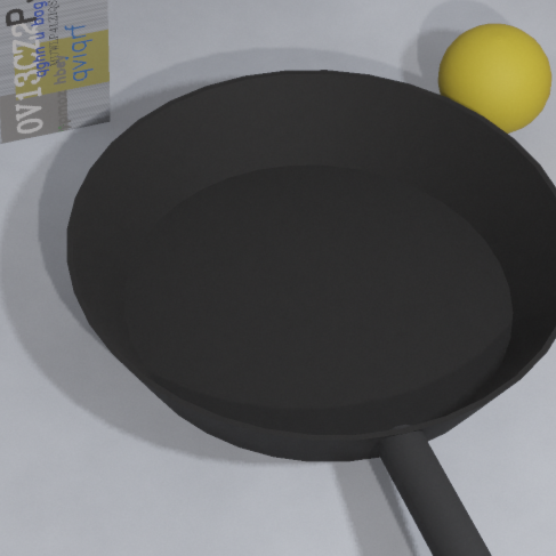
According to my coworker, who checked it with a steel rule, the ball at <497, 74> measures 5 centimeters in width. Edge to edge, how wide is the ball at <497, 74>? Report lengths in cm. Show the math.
Actual span = 5.0 cm (given)
Answer: 5.0 cm
